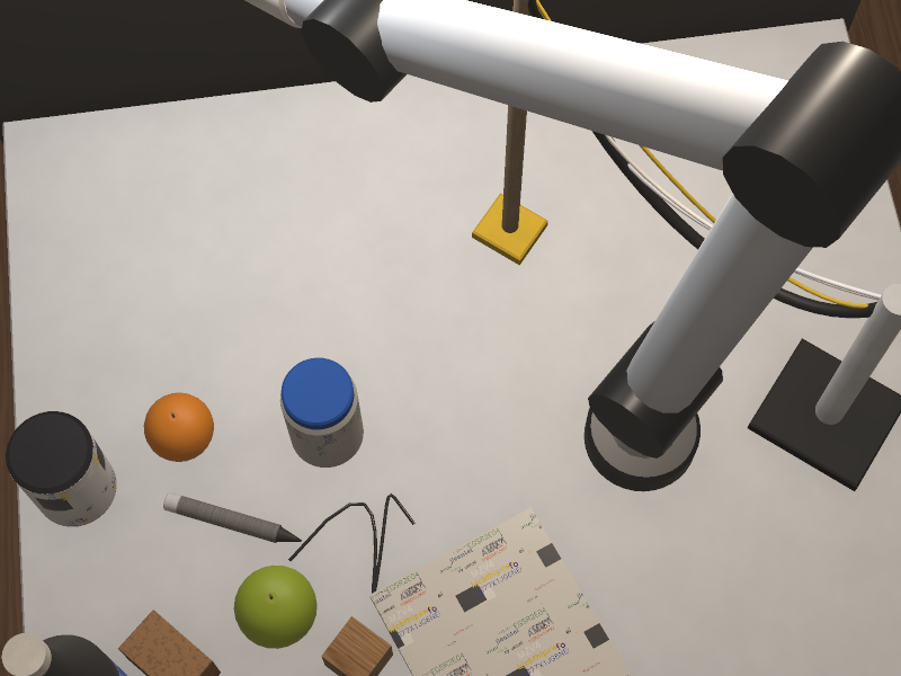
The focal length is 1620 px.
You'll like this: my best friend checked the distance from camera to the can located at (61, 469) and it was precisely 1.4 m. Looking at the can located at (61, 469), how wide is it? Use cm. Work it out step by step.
Depth = 140.0 cm (your figure)
Opposite edges: (27, 495), (96, 443)
Span in the image = √((96 - 27)² + (495 - 443)²) = 86 px
Real span = depth × span in the image / focal length = 140.0 × 86 / 1620 = 7.4 cm
